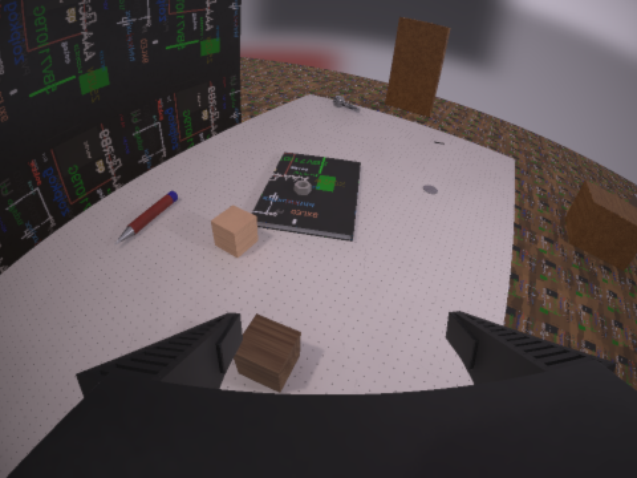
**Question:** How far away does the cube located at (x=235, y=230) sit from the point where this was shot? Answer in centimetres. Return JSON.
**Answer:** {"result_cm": 32.2}

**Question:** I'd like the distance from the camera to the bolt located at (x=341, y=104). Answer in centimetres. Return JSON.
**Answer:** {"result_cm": 71.2}

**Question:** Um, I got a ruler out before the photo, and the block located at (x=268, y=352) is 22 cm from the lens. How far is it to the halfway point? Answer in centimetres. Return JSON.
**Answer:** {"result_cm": 11}

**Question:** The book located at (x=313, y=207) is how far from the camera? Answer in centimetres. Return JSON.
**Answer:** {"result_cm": 40}

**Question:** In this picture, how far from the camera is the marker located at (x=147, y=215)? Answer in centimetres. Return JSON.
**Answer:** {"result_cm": 36.2}

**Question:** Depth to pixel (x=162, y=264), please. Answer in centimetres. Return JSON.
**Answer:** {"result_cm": 32.3}

